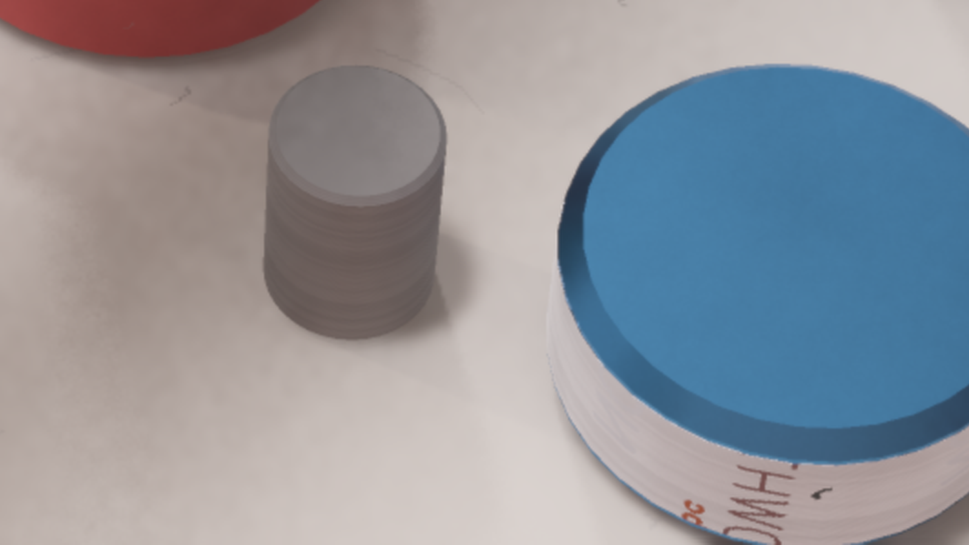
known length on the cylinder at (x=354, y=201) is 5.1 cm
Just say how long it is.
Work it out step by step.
Actual size = 5.1 cm (your figure)
There's nothing to calculate: the length is 5.1 cm.
